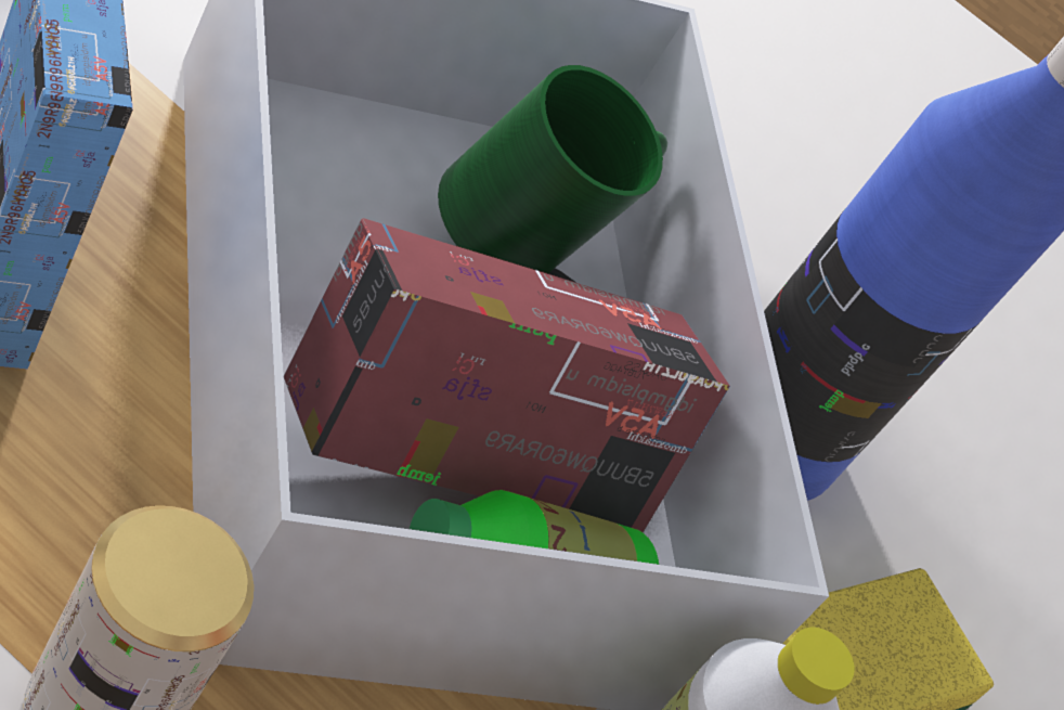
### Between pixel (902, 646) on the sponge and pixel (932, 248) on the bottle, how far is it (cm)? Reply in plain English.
It comes to 21.5 centimetres.

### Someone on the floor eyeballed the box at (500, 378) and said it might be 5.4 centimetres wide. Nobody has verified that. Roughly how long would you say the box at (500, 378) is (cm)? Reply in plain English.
Around 19.7 centimetres, longest side.

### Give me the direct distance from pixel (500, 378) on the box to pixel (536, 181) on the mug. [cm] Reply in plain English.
The distance is about 13.2 centimetres.

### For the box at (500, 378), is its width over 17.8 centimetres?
no

